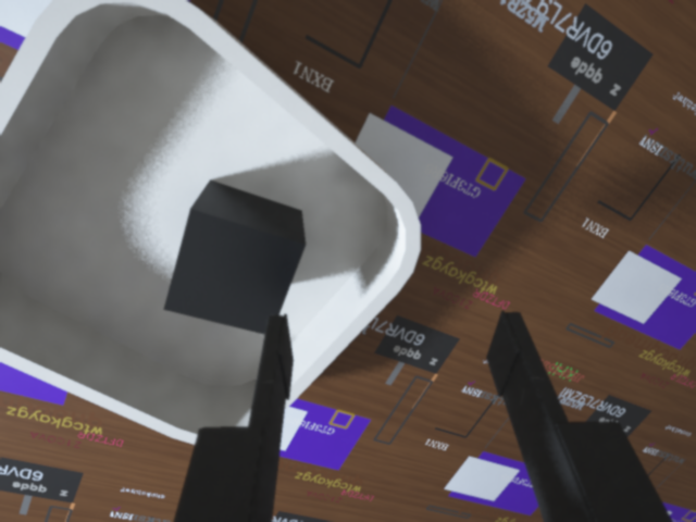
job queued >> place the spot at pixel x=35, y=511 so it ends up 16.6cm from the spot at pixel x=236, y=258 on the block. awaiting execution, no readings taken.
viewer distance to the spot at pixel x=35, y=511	23.8cm
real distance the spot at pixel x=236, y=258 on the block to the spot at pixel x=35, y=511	22cm
